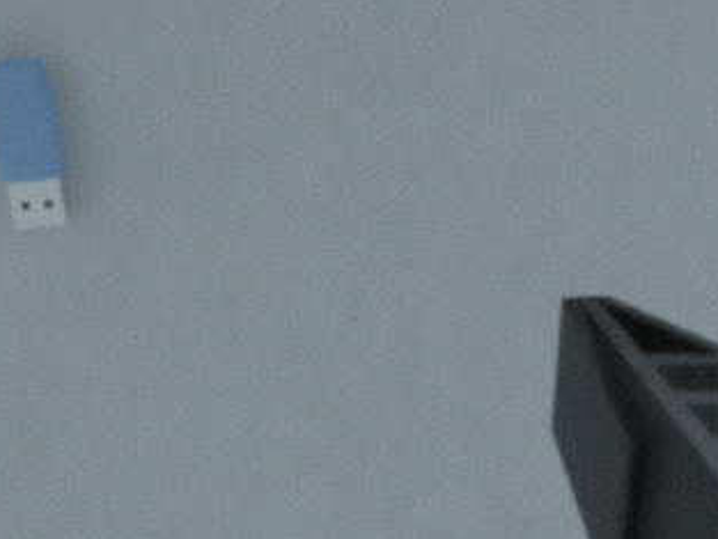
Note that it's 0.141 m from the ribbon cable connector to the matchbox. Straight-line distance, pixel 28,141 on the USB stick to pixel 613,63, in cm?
Somewhere around 13.1 cm.
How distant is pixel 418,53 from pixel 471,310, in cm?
About 6.5 cm.
